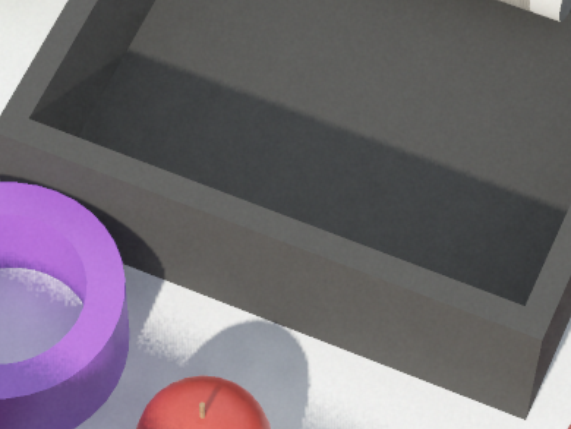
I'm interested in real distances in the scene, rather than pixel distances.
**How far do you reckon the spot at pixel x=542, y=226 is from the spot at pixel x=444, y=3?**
Approx. 13 centimeters

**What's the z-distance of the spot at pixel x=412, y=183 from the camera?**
Approx. 120 centimeters

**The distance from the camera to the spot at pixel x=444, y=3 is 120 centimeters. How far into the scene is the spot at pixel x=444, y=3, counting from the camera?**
120 centimeters

